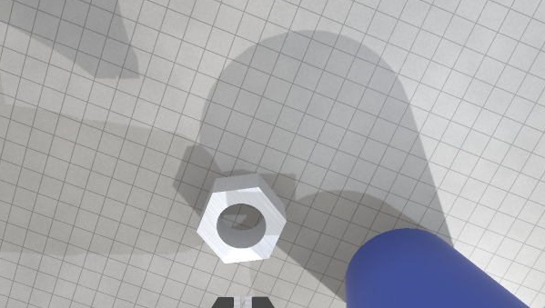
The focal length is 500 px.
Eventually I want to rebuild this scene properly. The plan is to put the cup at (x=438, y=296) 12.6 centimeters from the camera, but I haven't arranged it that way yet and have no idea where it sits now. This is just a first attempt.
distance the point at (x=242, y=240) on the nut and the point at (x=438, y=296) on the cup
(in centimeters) About 8.4 cm.
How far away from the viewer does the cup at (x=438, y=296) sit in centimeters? About 16 cm.
